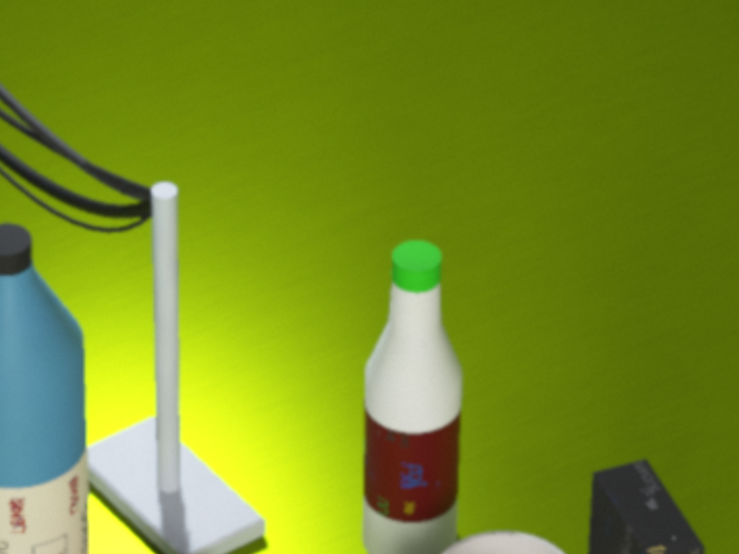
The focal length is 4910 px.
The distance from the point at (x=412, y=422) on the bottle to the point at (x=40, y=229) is 0.44 m.
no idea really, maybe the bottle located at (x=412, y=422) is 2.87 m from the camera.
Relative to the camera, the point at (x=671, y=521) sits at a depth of 2.89 m.
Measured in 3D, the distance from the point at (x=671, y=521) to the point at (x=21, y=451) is 0.39 m.
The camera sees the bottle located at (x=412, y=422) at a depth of 3.03 m.
